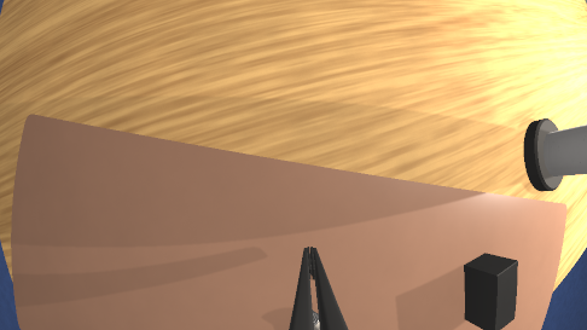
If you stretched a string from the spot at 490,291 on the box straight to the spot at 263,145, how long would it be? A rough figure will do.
0.24 m
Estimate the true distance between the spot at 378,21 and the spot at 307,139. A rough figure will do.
0.14 m
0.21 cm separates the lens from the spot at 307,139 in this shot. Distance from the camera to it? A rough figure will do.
Roughly 0.21 m. The 0.21 cm figure must have the wrong number or unit.
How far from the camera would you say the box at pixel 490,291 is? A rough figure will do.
0.18 m
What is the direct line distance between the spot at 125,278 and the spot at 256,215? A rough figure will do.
0.12 m
